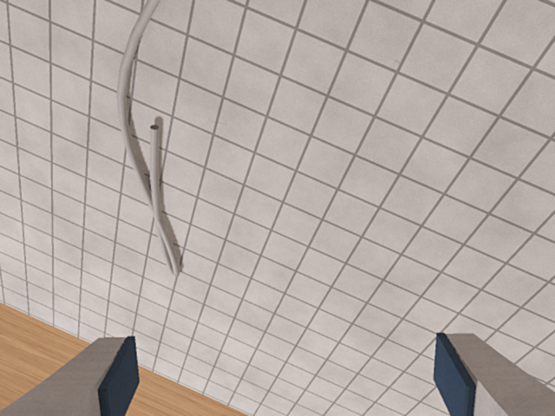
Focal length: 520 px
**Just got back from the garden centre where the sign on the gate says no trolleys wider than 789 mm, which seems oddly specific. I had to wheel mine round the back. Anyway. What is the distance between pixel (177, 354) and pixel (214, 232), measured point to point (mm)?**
My estimate is 198 mm.

